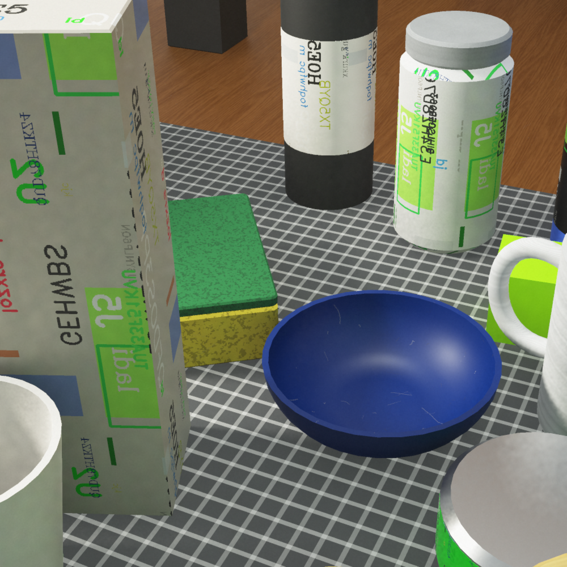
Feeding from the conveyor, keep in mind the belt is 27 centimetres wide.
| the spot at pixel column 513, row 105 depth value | 250 centimetres. |
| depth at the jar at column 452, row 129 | 54 centimetres. |
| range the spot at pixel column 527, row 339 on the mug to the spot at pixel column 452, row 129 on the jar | 13 centimetres. |
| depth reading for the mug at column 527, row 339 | 47 centimetres. |
